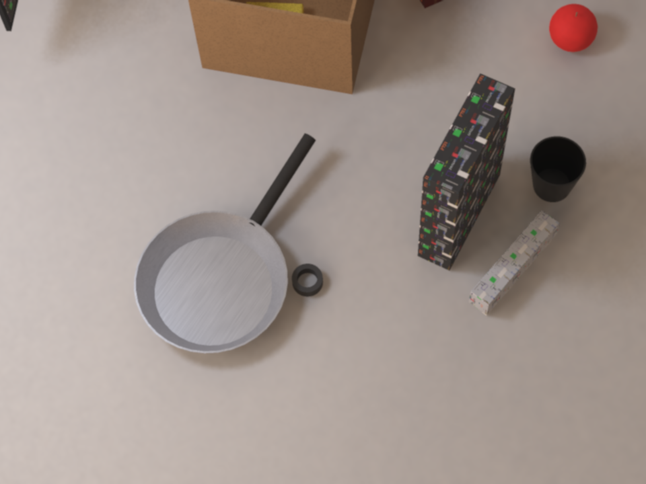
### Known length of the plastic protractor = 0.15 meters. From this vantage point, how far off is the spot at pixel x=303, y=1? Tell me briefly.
The depth is 2.59 meters.

